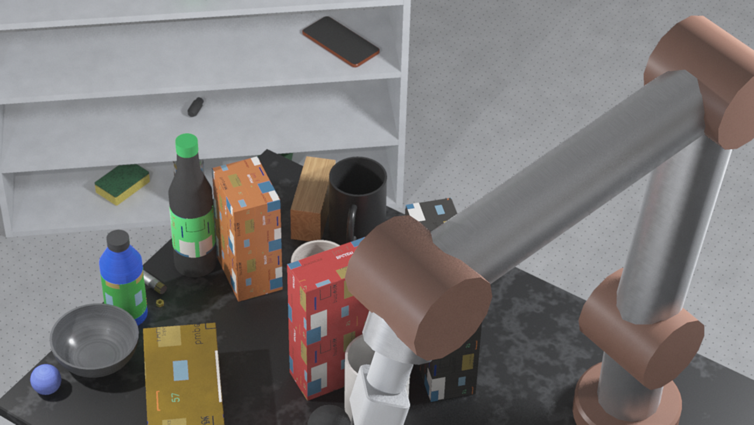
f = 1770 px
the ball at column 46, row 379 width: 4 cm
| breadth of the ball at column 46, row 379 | 4 cm |
